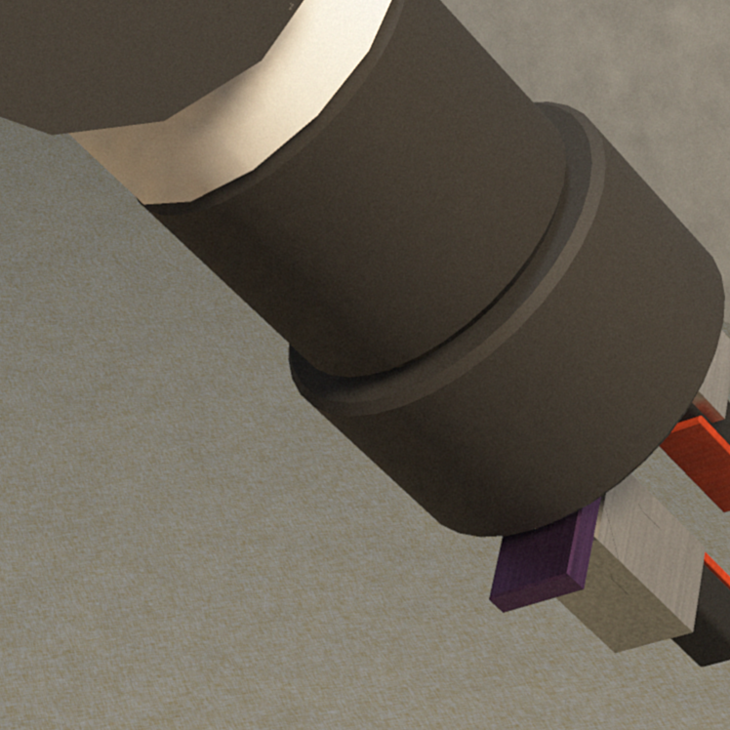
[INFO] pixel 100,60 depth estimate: 430 mm
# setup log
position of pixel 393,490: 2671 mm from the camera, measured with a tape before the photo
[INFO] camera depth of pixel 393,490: 2671 mm
